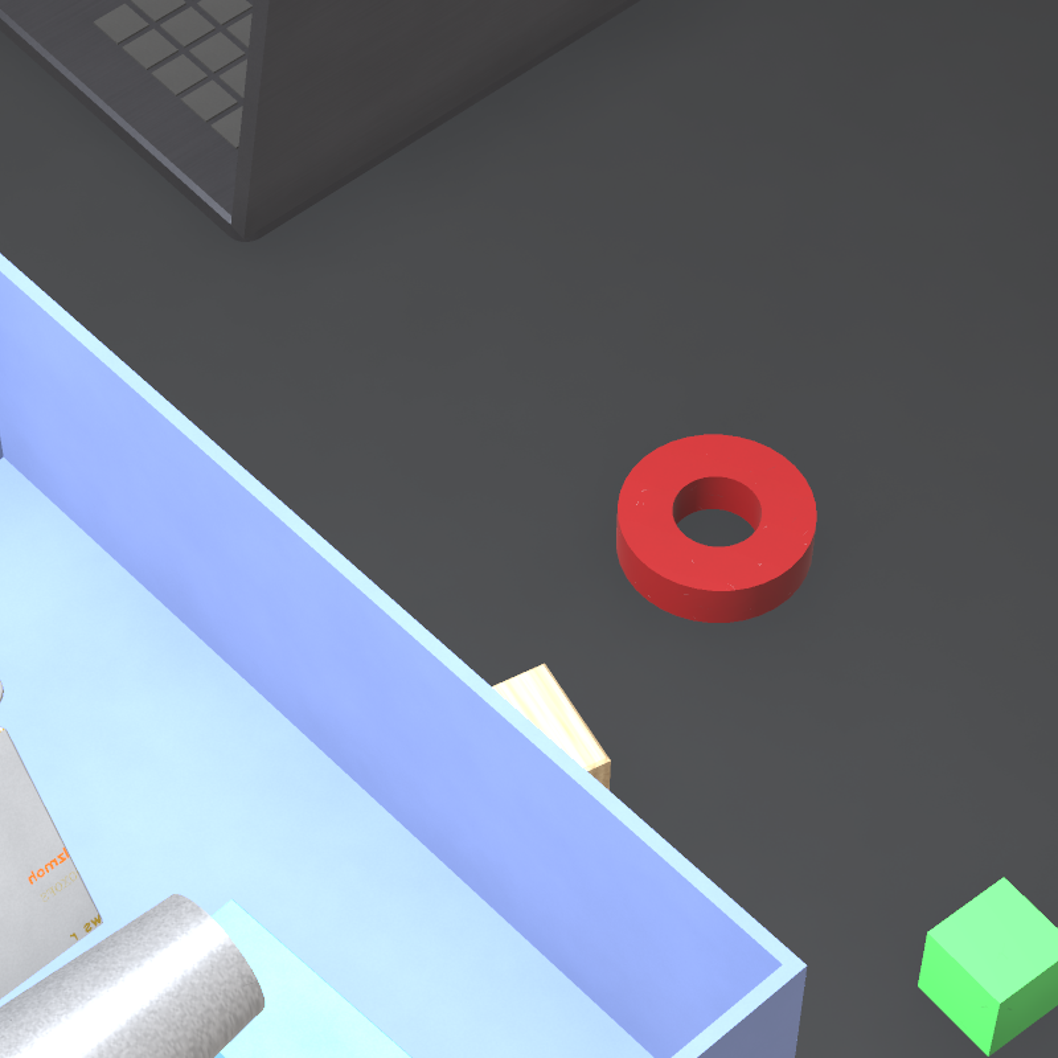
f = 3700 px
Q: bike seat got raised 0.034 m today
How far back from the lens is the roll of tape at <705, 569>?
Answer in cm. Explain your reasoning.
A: Physical size ≈ 7.1 cm
Opposite edges: (616, 529), (815, 529)
Size in the image = 815 − 616 = 199 px
Distance = focal length × physical size ÷ size in the image = 3700 × 7.1 ÷ 199 = 132.0 cm
